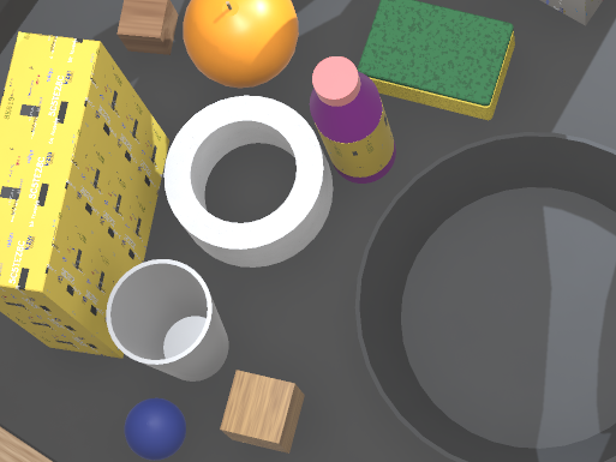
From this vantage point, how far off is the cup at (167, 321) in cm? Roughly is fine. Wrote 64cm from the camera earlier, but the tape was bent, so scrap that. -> 121
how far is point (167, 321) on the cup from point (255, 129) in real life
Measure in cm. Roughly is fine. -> 15
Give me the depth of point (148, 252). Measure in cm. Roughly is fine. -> 125
